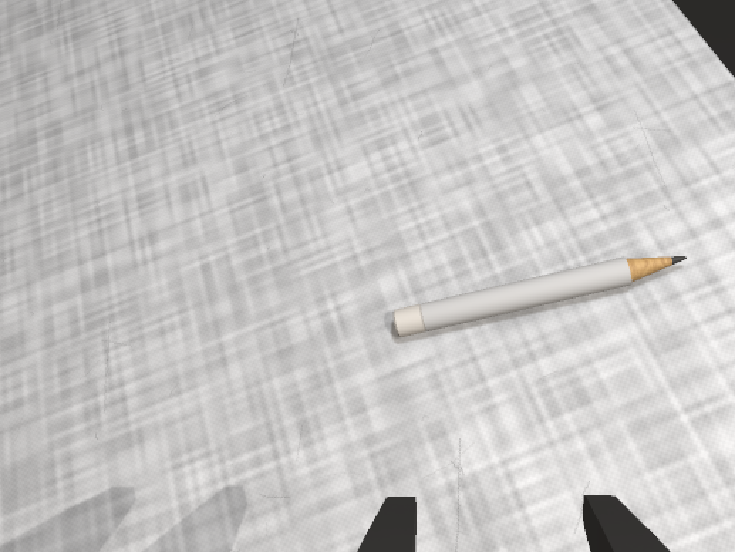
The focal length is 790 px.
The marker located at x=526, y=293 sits 37.6 cm from the camera.
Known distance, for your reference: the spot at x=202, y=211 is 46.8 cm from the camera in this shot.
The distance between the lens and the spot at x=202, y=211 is 46.8 cm.
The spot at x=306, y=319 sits 41.5 cm from the camera.
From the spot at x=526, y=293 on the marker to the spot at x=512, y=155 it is 9.5 cm.
